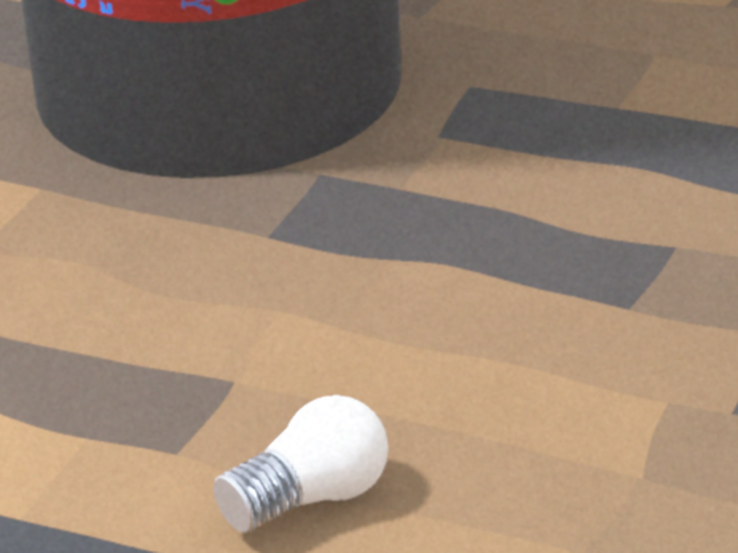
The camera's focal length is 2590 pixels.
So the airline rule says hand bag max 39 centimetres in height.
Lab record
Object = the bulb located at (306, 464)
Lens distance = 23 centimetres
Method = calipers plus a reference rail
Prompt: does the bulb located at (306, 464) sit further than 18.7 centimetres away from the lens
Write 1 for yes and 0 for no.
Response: 1

